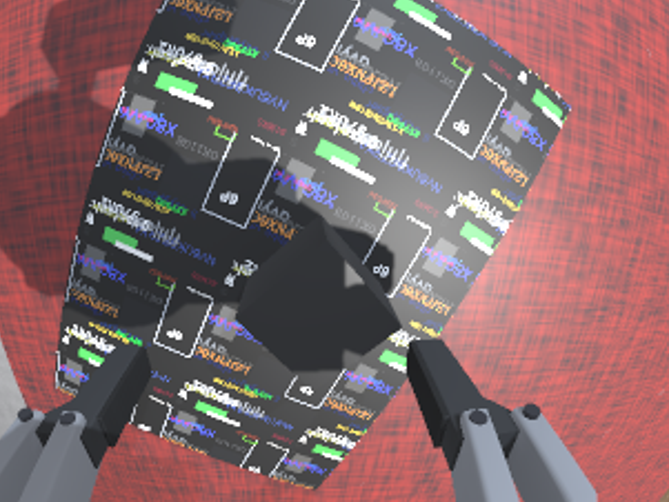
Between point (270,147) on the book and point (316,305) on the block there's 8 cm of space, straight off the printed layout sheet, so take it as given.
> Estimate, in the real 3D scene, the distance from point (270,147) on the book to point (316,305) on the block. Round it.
8 cm
